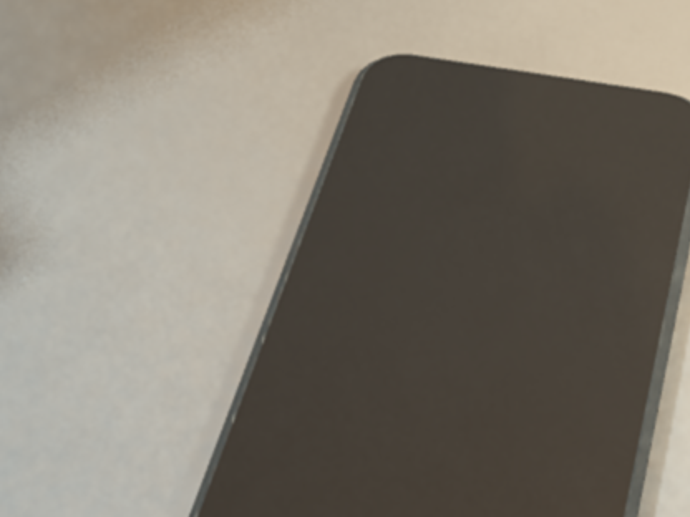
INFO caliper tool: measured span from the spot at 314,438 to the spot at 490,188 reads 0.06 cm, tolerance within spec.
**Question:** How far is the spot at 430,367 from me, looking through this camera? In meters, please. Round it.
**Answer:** It's 0.3 metres away.

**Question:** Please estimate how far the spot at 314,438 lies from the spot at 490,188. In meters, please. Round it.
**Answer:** 0.06 cm can't be right. It looks like about 0.06 metres.

